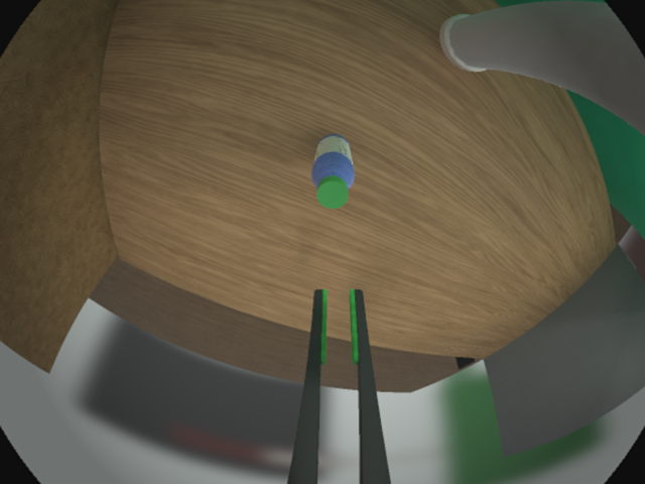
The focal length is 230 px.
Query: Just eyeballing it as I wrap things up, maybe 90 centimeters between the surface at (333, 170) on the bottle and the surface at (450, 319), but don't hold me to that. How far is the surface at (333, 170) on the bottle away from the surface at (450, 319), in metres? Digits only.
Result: 0.654
